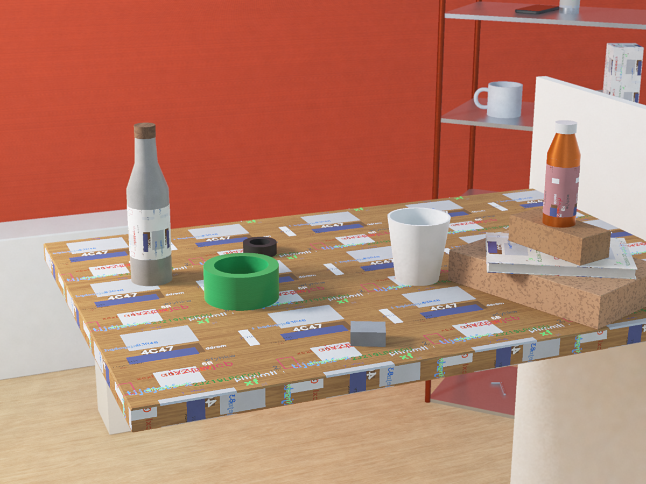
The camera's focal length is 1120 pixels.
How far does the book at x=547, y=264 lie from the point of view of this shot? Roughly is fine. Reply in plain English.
Estimated at 152 cm.

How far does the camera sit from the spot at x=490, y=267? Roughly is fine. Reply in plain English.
I'd estimate 153 cm.

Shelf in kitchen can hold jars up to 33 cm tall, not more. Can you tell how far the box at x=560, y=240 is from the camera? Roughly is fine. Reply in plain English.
153 cm.

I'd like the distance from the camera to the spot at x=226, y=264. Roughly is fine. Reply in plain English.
Looks like 159 cm.

